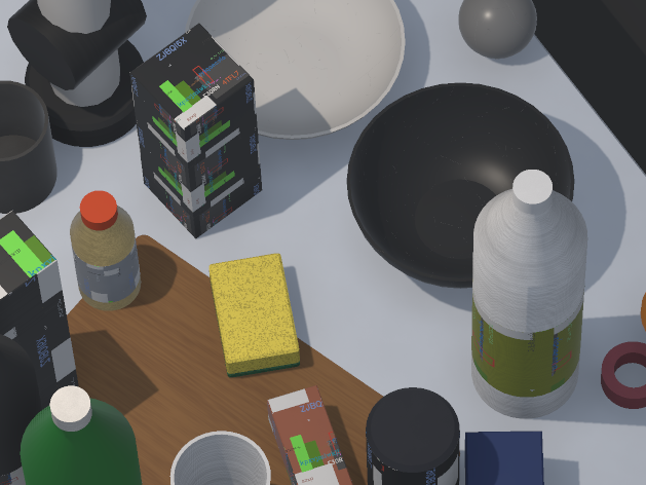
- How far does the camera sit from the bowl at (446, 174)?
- 11.4 feet
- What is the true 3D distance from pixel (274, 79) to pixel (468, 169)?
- 0.6 feet
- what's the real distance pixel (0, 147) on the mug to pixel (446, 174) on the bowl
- 1.2 feet
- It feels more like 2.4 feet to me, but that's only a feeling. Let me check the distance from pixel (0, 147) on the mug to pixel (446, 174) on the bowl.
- 1.2 feet
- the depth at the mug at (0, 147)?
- 11.5 feet
